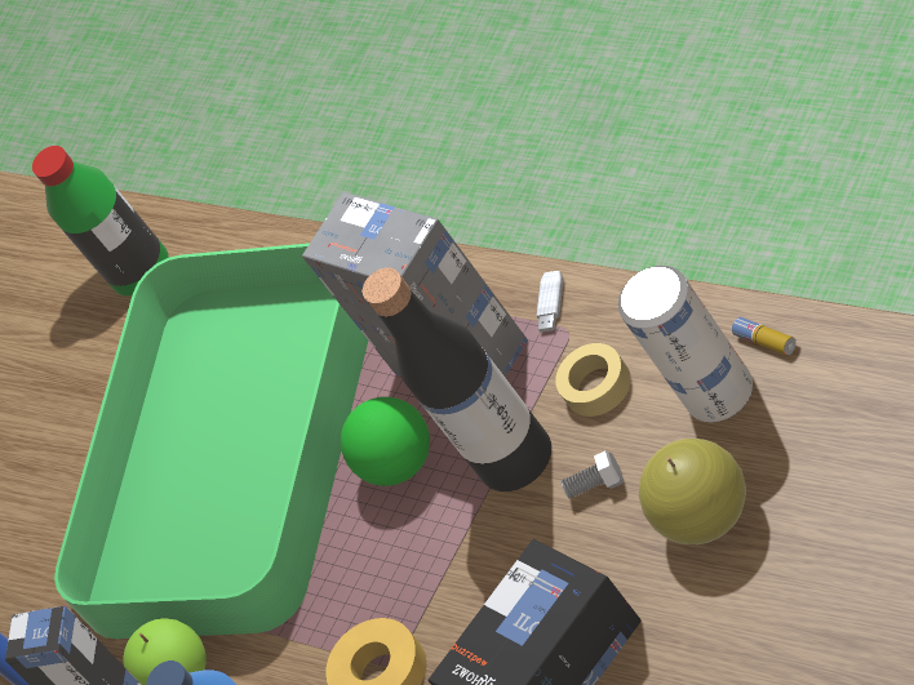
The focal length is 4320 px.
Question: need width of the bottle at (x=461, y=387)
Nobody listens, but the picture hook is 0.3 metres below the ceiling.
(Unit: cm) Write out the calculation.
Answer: Depth ≈ 310.0 cm
Edges: (420, 402), (485, 352)
Apparent size = √((485 − 420)² + (402 − 352)²) = 82 px
Real size = depth × apparent size / focal length = 310.0 × 82 / 4320 = 5.9 cm
